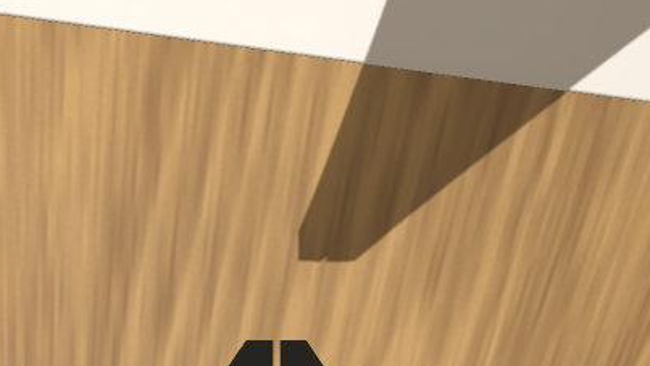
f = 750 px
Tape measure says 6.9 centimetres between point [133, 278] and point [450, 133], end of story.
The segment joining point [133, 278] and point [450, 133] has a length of 6.9 centimetres.
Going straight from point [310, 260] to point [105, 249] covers 4.1 centimetres.
